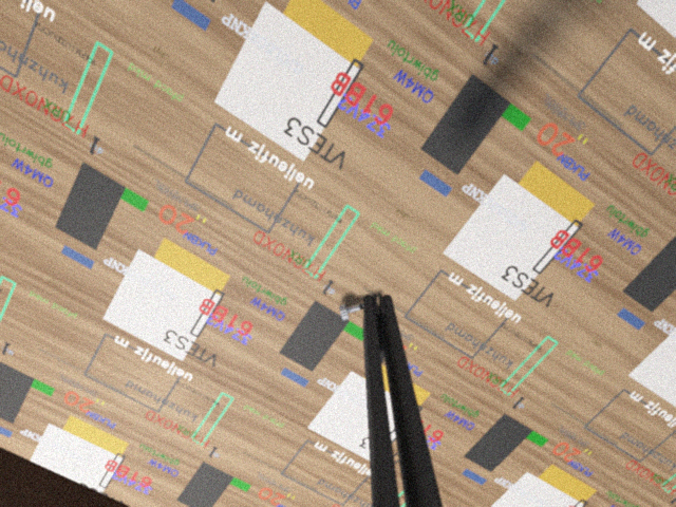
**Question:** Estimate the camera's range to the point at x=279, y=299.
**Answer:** 26.8 centimeters

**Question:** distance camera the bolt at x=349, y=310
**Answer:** 26.1 centimeters

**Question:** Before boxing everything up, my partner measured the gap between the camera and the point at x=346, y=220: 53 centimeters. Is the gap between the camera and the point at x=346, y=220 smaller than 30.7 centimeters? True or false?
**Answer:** false

